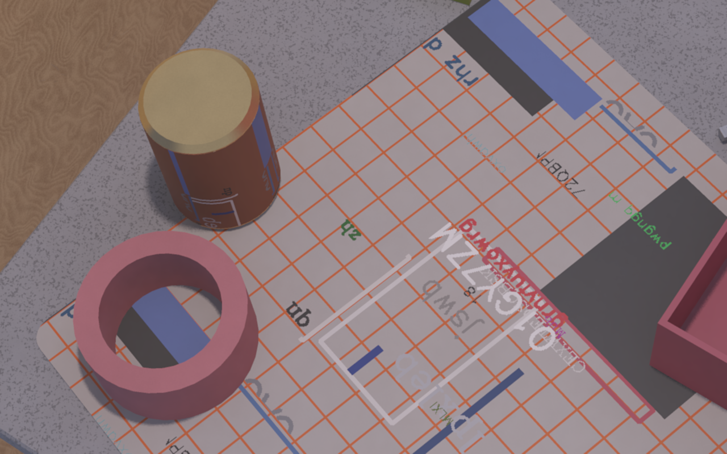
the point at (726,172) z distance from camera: 106.4 cm
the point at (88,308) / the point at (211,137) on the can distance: 13.1 cm
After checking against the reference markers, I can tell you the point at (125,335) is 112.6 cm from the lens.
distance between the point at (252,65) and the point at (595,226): 28.1 cm
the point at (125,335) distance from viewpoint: 112.6 cm
